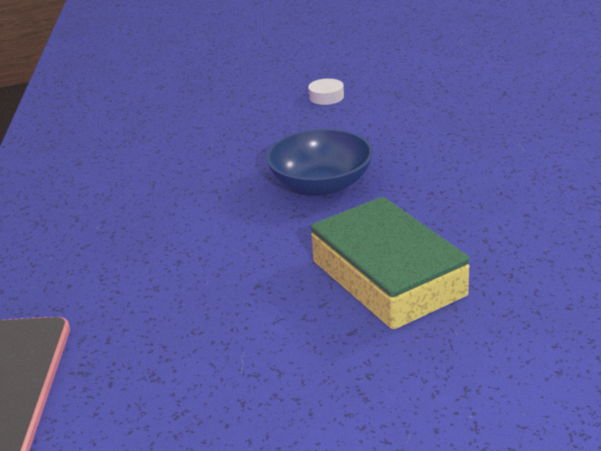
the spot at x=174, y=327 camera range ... 24.9 in
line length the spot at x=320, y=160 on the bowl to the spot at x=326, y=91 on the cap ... 5 in
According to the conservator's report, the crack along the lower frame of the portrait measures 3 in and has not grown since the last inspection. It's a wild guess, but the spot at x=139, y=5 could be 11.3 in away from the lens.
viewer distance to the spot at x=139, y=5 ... 47.5 in
